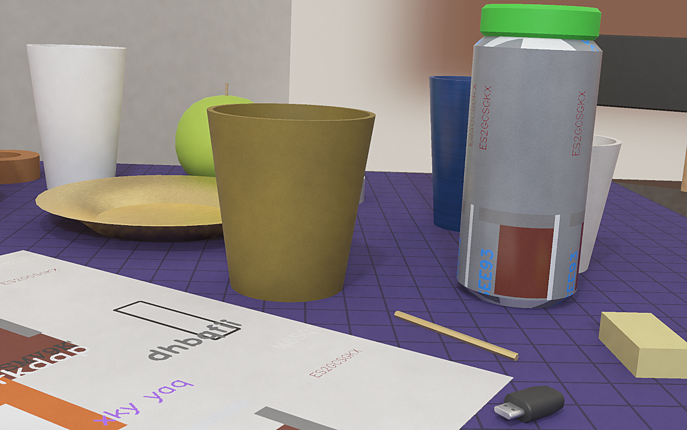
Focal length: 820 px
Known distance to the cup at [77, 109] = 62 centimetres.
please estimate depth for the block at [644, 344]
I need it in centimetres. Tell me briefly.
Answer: Depth: 33.5 centimeters.
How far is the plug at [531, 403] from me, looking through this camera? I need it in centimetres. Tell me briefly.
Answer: That's 28.9 centimeters.
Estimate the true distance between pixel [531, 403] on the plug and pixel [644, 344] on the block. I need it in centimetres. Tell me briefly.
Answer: Straight line: 7.5 centimeters.
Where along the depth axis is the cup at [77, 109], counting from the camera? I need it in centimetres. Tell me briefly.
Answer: From what you told me, 62 centimeters.
